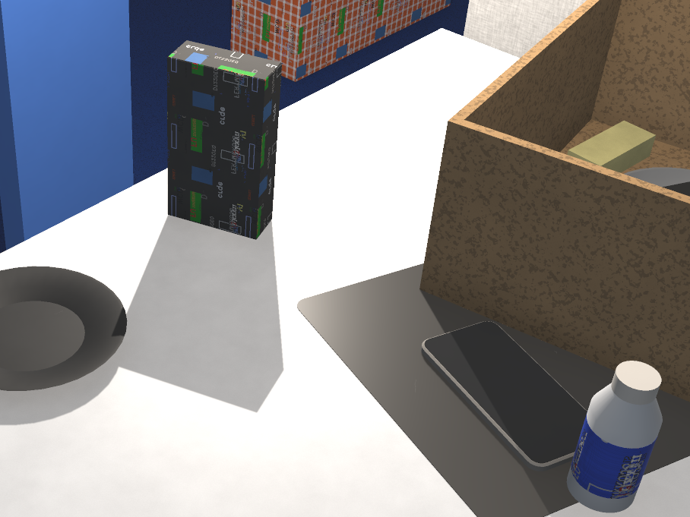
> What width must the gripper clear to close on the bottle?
1.9 inches
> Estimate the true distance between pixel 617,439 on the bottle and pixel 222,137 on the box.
17.2 inches
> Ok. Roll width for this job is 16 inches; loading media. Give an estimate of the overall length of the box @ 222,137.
6.7 inches
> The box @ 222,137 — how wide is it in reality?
3.9 inches
